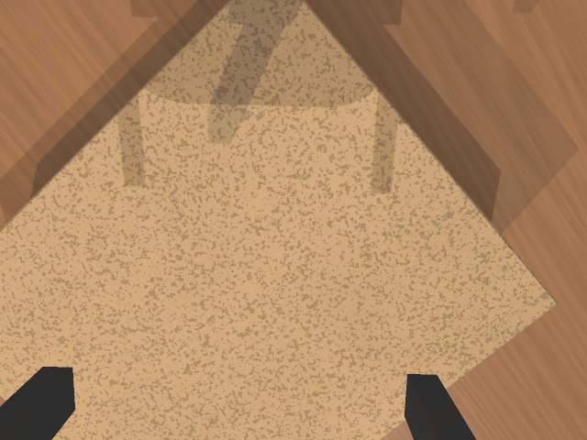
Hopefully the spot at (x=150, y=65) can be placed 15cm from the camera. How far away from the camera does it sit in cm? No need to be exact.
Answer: The camera depth at the spot at (x=150, y=65) is 22cm.
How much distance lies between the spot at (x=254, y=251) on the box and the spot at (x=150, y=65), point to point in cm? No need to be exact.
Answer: As the crow flies, the spot at (x=254, y=251) on the box to the spot at (x=150, y=65) is 11cm.
